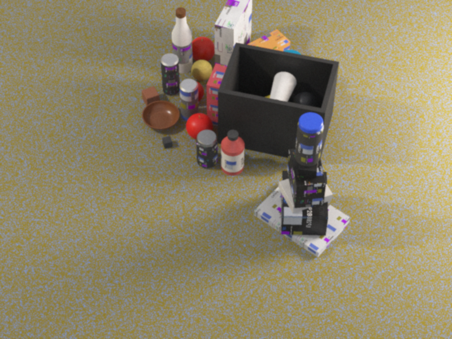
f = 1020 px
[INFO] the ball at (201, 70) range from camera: 10.1 ft
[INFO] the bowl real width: 0.4 ft
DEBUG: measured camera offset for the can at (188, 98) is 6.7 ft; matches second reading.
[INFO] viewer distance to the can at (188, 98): 6.7 ft
